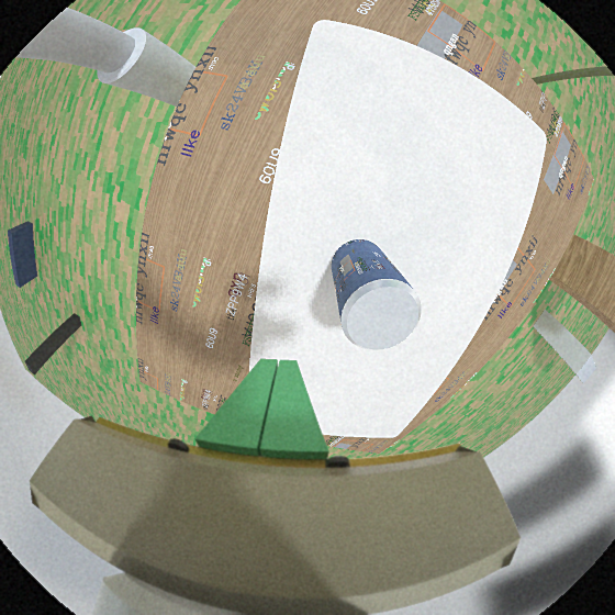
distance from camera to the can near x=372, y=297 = 16.7 cm
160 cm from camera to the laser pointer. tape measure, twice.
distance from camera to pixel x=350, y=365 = 36.6 cm
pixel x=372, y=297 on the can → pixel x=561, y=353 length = 217.1 cm
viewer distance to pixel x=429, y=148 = 20.4 cm
